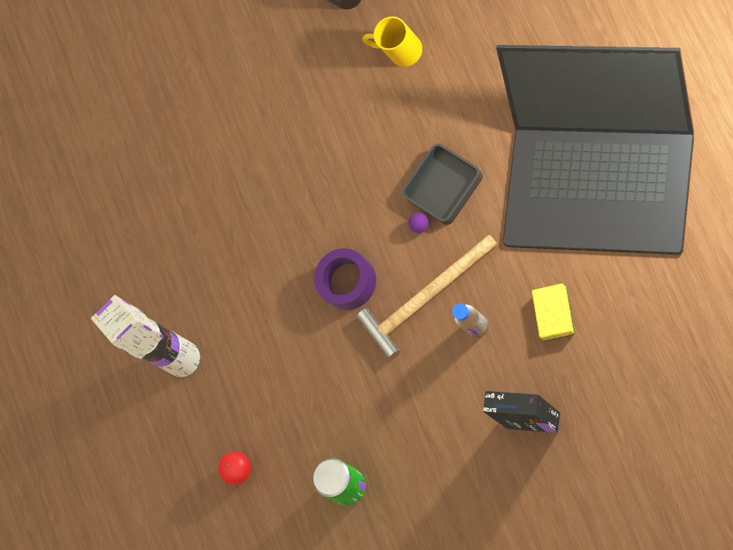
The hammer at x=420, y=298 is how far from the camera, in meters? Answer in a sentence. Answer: The depth is 4.87 m.
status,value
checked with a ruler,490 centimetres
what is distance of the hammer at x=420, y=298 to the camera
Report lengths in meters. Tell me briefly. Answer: 4.9 m, going by the figure you gave.
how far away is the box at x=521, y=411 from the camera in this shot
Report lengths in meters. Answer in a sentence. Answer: It's 4.63 m away.
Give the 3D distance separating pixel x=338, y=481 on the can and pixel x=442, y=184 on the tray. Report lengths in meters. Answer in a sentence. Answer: I get 0.64 m.
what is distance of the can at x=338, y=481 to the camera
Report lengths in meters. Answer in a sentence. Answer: That's 4.77 m.
